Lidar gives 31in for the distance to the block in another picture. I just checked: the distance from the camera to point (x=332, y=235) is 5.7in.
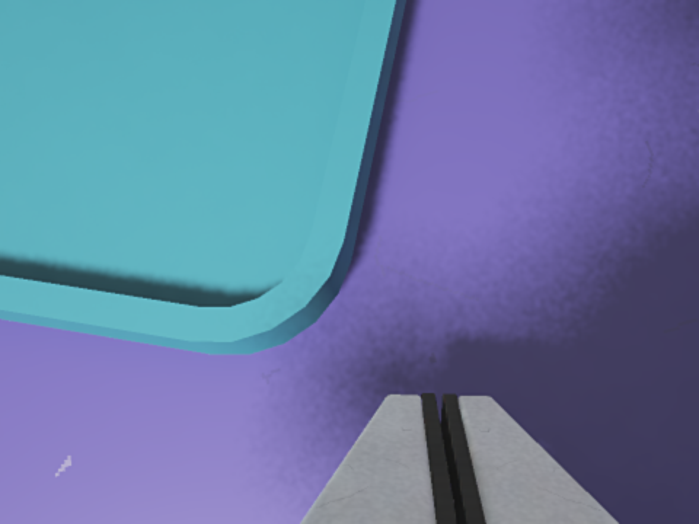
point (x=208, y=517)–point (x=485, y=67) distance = 4.8in
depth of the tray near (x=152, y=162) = 6.6in
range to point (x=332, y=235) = 5.7in
